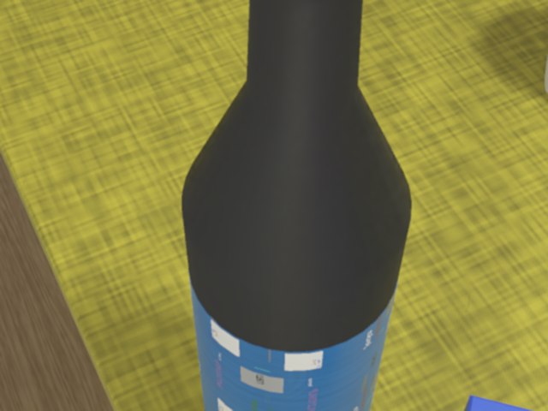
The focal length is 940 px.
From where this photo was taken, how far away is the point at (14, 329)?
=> around 1187 millimetres
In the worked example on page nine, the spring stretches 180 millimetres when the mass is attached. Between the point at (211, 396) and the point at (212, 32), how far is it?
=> around 312 millimetres
